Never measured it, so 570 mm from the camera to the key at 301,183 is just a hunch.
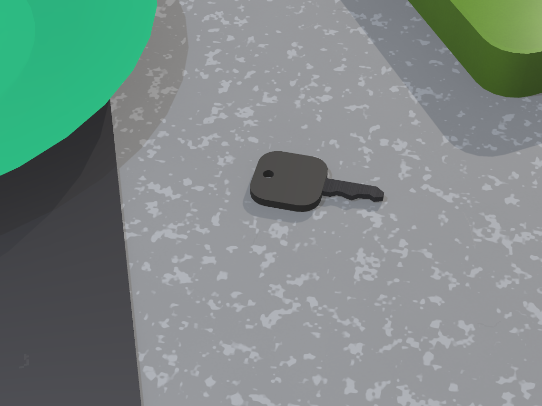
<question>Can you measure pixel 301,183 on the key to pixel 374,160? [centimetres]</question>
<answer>3.1 centimetres</answer>
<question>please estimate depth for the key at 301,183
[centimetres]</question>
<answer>41.2 centimetres</answer>
